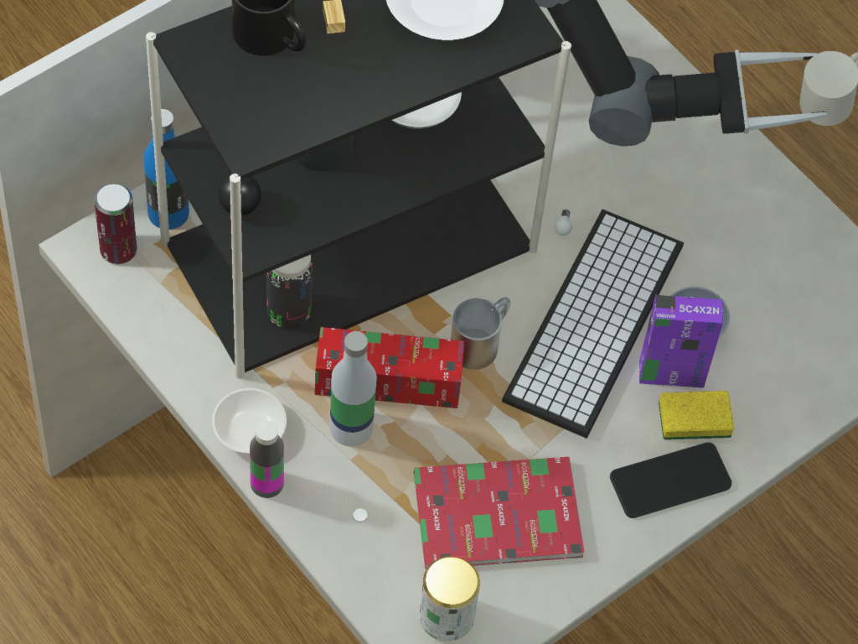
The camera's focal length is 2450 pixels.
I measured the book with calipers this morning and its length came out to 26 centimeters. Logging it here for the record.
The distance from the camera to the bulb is 428 centimeters.
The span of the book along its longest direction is 26 centimeters.
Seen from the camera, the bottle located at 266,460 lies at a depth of 390 centimeters.
